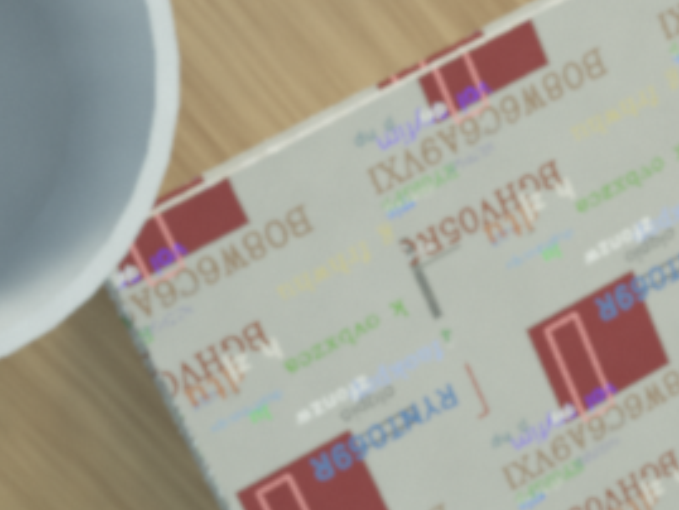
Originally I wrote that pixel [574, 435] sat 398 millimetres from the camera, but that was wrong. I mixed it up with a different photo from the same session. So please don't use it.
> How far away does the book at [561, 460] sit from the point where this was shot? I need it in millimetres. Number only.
302
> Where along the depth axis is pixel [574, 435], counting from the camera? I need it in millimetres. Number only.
302
